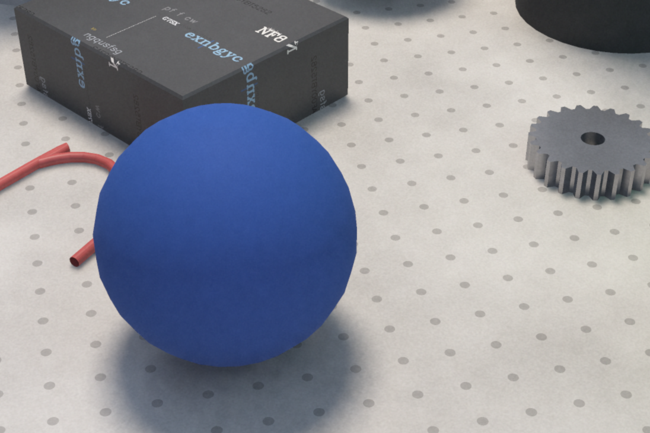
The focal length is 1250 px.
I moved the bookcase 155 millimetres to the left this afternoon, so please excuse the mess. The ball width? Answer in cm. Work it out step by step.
Distance ≈ 30.6 cm
Edges: (132, 142), (318, 327)
Apparent size = √((318 − 132)² + (327 − 142)²) = 262 px
Actual size = distance × apparent size / focal length = 30.6 × 262 / 1250 = 6.4 cm
